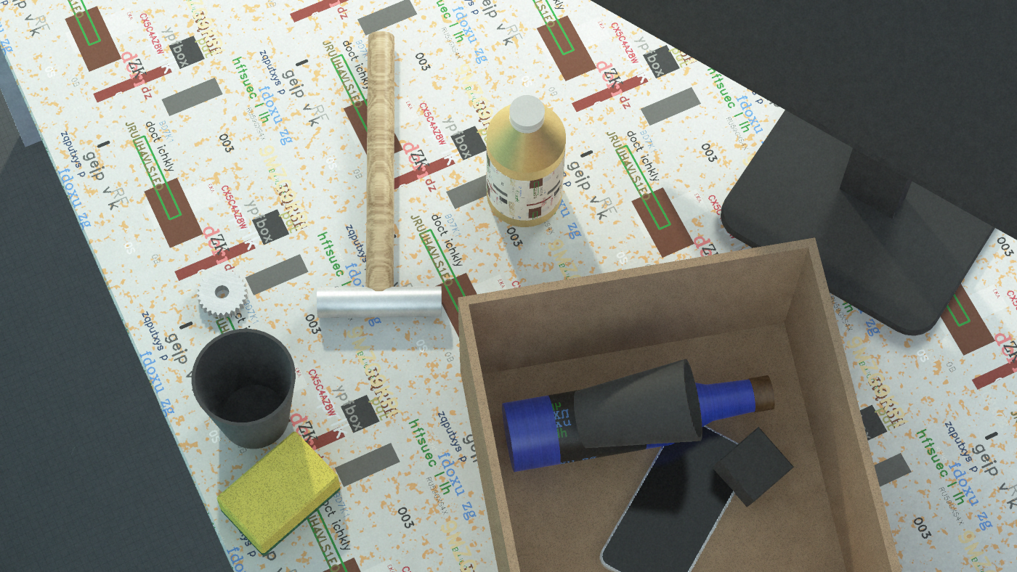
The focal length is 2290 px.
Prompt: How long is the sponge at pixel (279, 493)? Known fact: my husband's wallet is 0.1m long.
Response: 0.09m.

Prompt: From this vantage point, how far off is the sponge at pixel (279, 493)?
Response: 1.95m.

